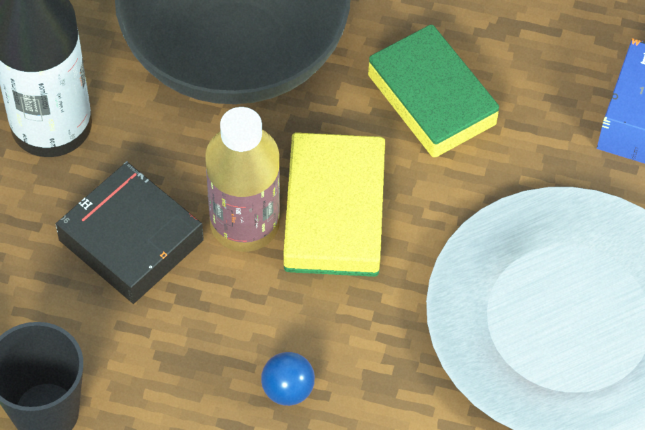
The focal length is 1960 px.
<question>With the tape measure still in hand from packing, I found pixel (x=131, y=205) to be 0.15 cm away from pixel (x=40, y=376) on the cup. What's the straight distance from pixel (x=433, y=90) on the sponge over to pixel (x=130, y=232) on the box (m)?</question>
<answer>0.27 m</answer>
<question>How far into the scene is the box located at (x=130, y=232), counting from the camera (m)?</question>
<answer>1.5 m</answer>
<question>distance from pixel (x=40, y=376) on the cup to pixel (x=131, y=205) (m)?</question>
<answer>About 0.15 m, going by the photo. Is 0.15 cm a typo?</answer>
